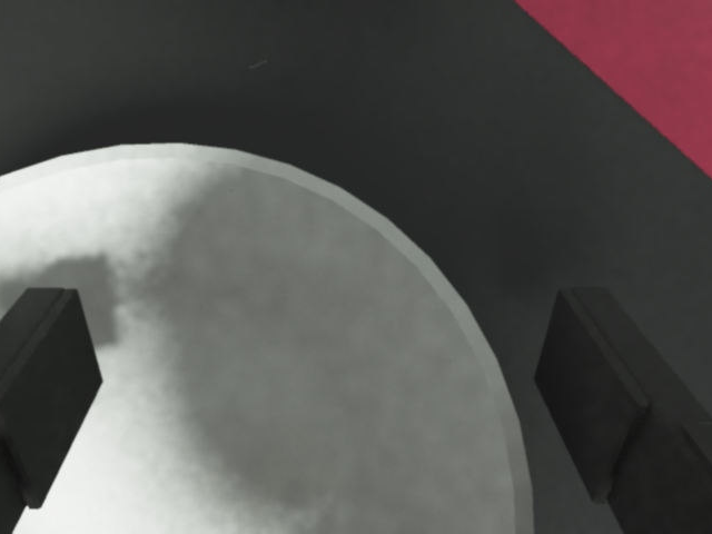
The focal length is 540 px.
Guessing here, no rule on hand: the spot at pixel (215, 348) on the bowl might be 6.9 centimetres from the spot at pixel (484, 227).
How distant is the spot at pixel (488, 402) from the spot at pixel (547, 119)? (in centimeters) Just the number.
9.1
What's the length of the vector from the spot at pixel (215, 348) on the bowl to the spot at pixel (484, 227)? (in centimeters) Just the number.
7.2
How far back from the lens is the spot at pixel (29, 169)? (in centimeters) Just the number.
9.3
